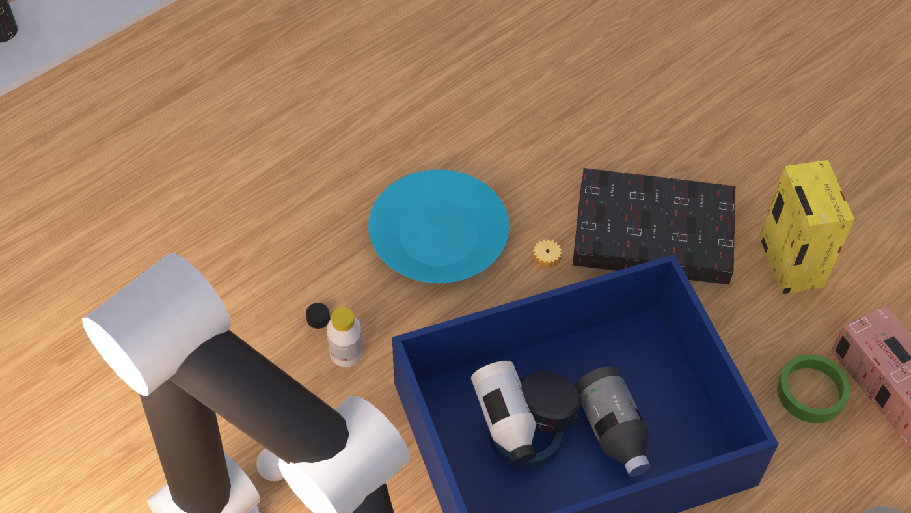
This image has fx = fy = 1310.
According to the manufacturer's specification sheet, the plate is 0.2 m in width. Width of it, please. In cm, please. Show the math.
Physical span ~ 20.0 cm (given)
There's nothing to calculate: the width is 20.0 cm.
